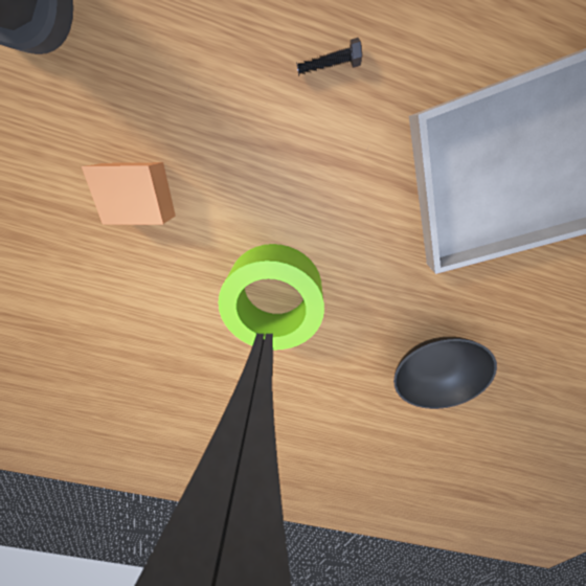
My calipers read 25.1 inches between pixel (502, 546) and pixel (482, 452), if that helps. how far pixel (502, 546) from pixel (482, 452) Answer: 25.1 inches
